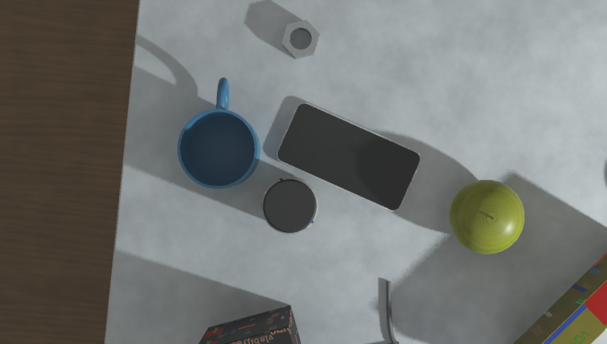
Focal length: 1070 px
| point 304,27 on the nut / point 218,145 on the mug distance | 166 mm |
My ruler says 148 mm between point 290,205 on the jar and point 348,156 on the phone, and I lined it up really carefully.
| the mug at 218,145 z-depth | 1226 mm |
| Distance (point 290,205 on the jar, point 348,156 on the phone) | 148 mm |
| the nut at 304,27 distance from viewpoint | 1209 mm |
